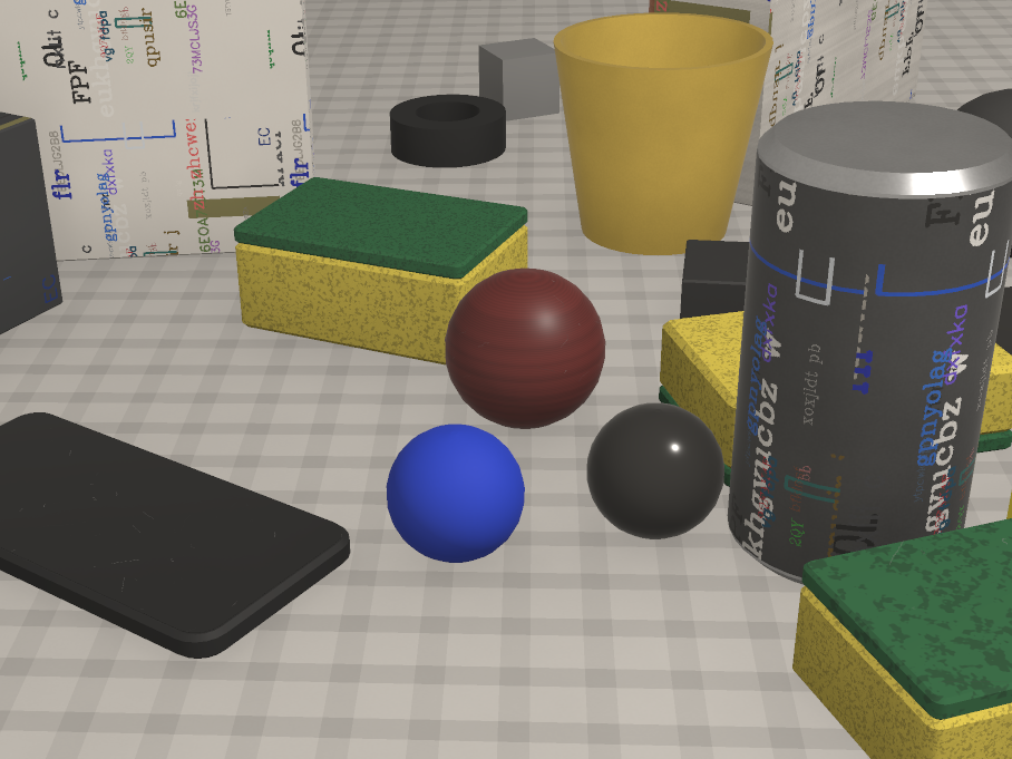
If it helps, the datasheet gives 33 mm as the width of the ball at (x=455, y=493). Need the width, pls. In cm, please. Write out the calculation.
Real span ≈ 3.3 cm, as given
So the width is 3.3 cm.
